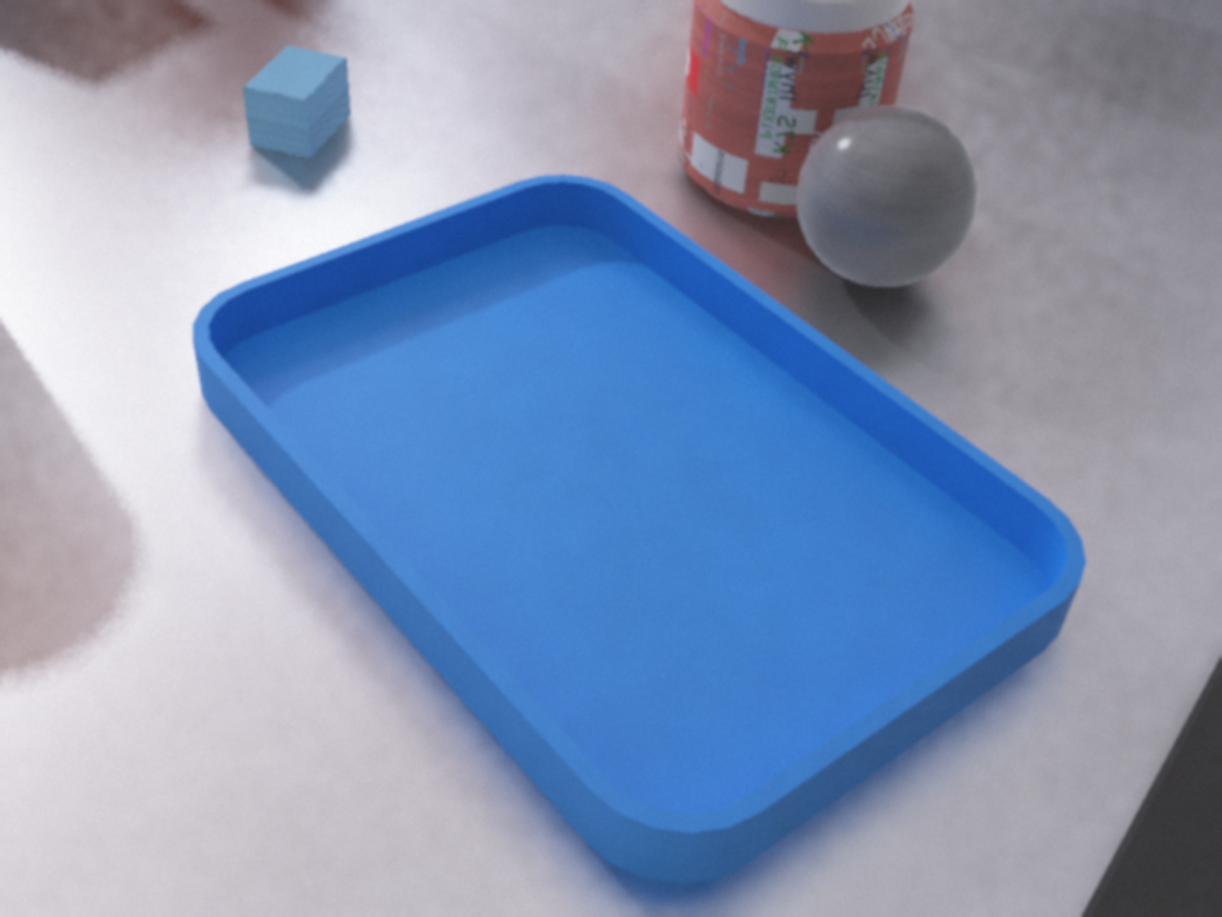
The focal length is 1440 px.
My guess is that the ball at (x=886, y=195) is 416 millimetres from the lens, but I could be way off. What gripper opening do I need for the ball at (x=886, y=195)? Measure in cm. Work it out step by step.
Distance ≈ 52.5 cm
Edge pixels: (797, 195), (976, 195)
Apparent size = 976 − 797 = 179 px
Actual size = distance × apparent size ÷ focal length = 52.5 × 179 ÷ 1440 = 6.5 cm
